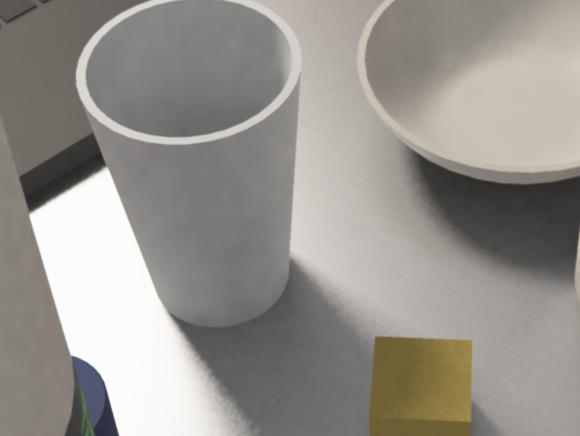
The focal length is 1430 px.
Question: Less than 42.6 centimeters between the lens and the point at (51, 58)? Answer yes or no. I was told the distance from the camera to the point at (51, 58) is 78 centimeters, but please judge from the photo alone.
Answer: No.

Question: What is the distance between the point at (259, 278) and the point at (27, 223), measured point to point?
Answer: 23.1 centimeters.

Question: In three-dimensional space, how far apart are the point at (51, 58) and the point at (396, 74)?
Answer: 14.8 centimeters.

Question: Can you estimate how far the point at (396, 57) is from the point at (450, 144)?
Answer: 4.5 centimeters.

